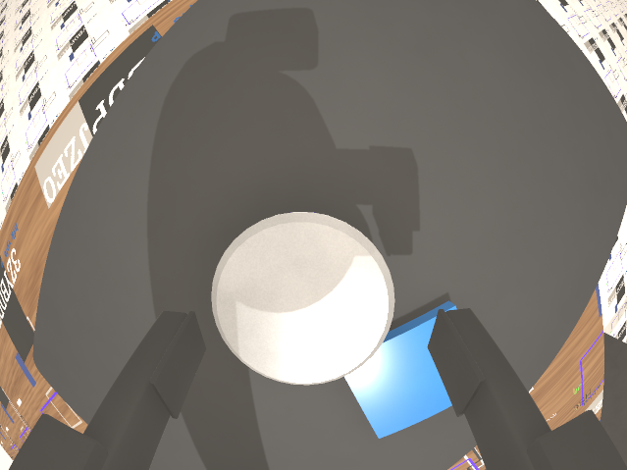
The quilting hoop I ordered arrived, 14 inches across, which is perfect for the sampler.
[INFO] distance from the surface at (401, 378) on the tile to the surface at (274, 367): 3.2 inches
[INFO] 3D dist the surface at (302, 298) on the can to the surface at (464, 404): 3 inches
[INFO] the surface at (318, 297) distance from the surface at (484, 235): 4.4 inches
